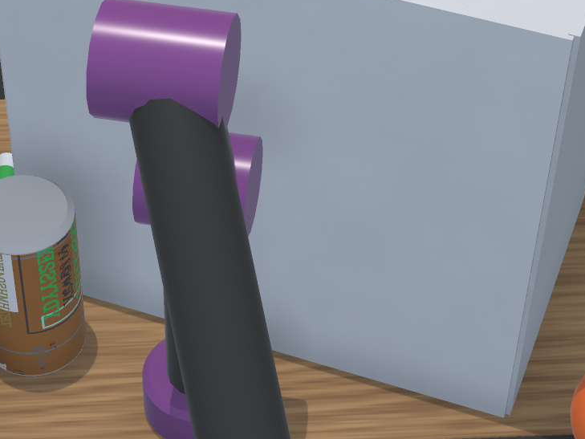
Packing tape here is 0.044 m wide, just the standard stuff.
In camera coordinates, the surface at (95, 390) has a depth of 1.115 m.
